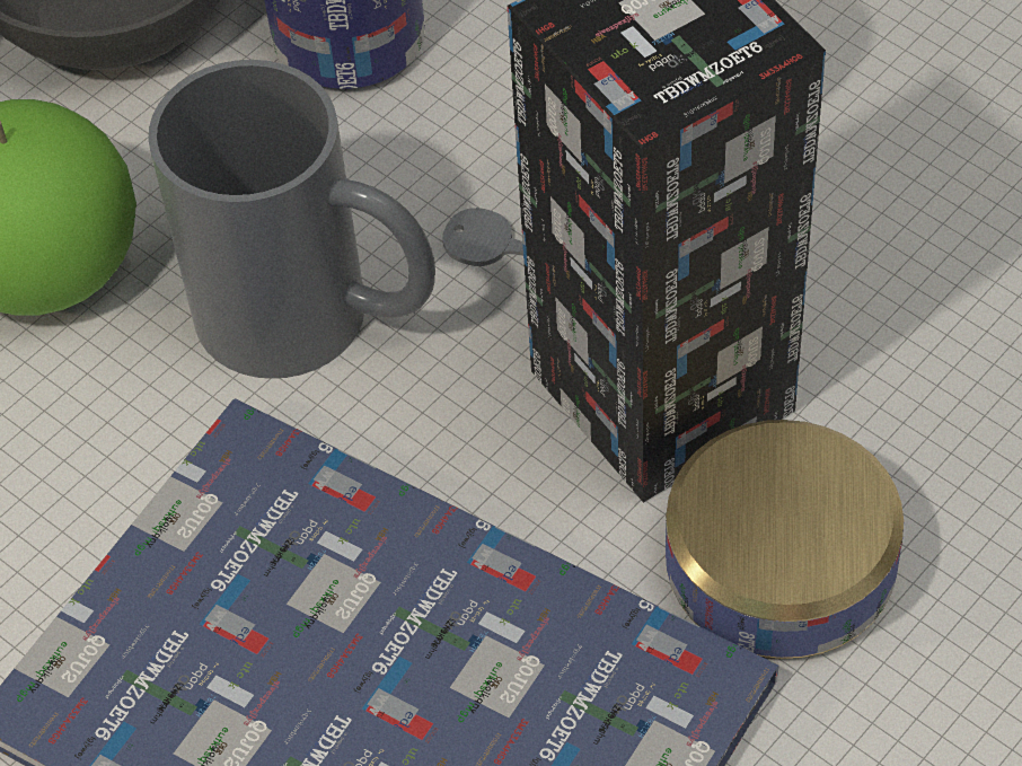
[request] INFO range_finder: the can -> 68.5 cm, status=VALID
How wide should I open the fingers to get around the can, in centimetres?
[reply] 6.4cm.
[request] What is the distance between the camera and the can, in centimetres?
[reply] 68.5cm.
